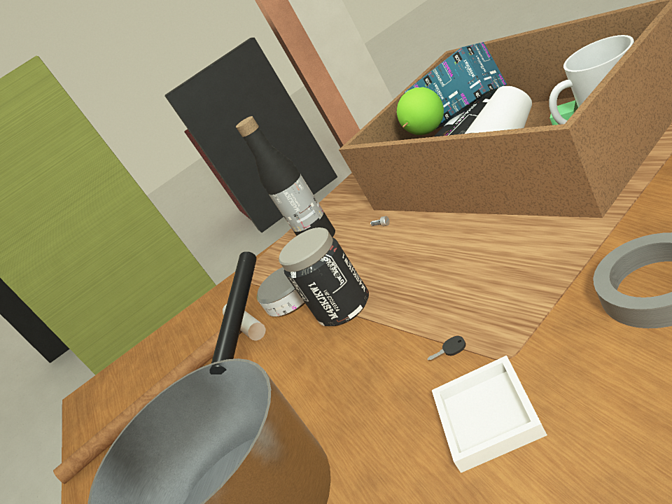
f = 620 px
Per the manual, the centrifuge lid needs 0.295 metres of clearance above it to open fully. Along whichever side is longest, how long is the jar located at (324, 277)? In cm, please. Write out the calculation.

Distance from the camera ≈ 79.5 cm
Edges: (297, 236), (351, 318)
Size in the image = sqrt((351 - 297)^2 + (318 - 236)^2) = 98 px
True size = distance from the camera * size in the image / focal length = 79.5 * 98 / 620 = 12.6 cm
